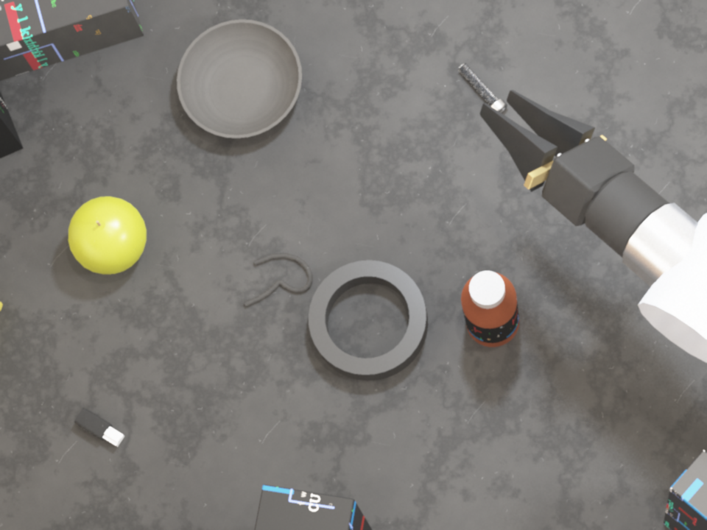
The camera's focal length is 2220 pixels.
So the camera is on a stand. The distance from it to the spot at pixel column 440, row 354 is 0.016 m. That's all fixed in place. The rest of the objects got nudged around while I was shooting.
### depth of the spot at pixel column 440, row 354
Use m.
It looks closer to 2 m, so I'd double-check that 0.016 m.

